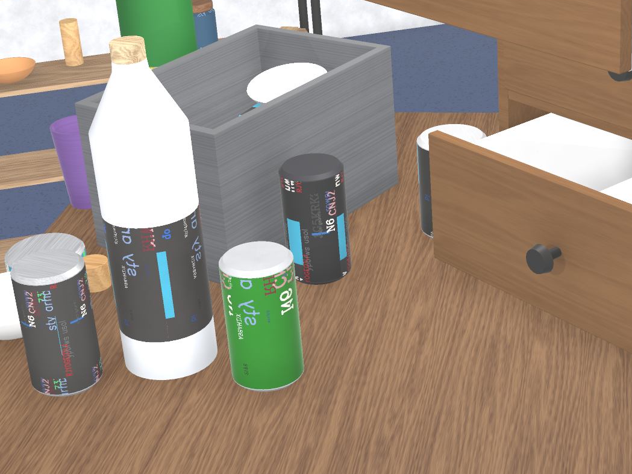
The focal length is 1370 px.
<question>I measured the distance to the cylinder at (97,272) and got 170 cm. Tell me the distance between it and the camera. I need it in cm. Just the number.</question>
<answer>170</answer>
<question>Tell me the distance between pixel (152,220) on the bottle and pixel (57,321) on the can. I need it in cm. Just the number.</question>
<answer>15</answer>
